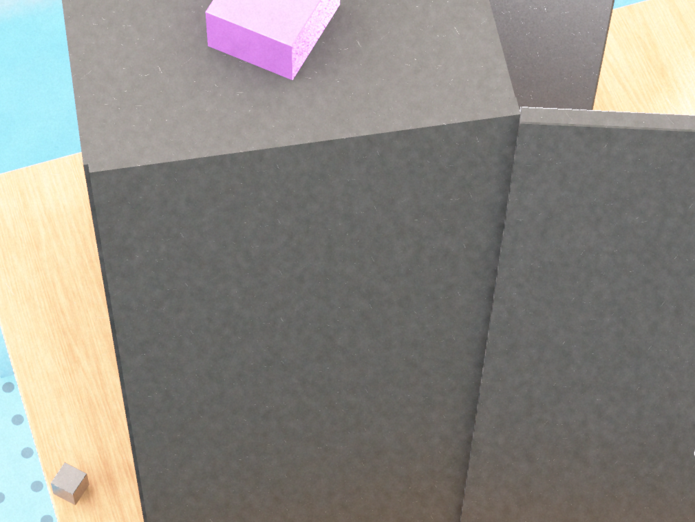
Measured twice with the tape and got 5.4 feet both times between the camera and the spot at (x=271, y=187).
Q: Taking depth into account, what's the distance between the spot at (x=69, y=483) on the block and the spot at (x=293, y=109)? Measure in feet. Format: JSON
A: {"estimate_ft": 2.7}
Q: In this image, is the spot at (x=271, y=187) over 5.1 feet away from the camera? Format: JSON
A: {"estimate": true}
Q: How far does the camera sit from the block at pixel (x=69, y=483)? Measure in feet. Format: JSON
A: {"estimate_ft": 7.6}
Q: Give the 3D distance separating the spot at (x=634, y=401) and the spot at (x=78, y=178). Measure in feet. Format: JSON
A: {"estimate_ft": 2.9}
